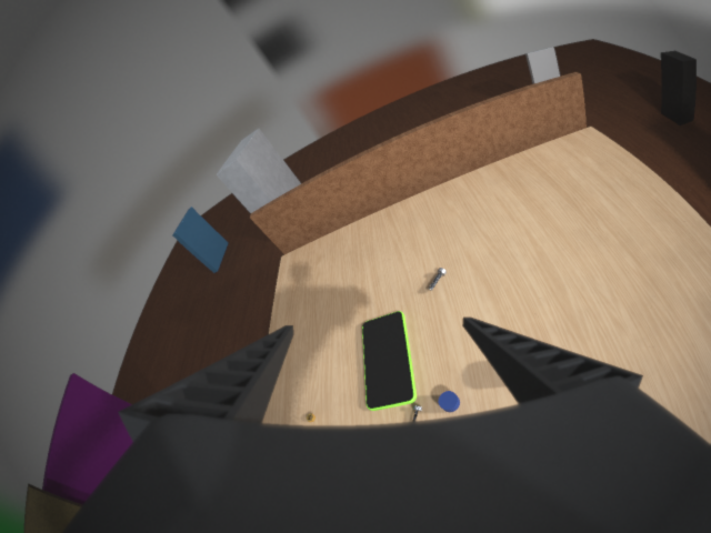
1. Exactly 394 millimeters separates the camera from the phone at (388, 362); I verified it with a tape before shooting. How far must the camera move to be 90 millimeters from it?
304 millimeters
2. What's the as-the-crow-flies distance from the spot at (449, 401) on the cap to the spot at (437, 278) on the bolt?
196 millimeters
